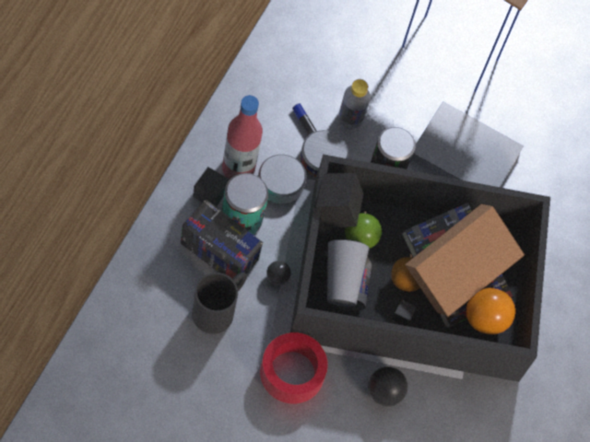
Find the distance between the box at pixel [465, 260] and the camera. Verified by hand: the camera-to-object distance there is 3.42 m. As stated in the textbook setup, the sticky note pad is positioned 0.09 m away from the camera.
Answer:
3.42 m.
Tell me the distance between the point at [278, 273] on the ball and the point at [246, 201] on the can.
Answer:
Around 0.18 m.
